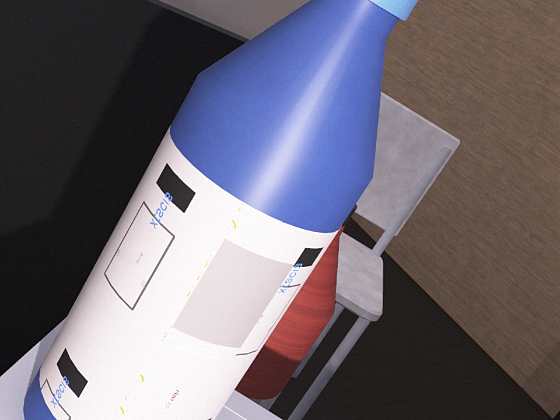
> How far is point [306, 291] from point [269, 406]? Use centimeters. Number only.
10.8
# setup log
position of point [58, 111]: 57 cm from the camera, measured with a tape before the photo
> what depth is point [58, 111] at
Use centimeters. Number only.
57
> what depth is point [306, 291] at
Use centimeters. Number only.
50.5
